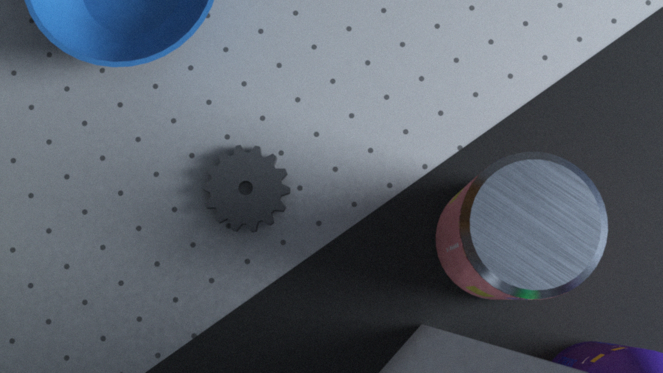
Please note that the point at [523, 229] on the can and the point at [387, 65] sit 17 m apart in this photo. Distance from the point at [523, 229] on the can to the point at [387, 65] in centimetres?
About 16.8 cm, going by the photo. Is 17 m a typo?
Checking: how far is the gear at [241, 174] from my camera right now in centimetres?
57 cm
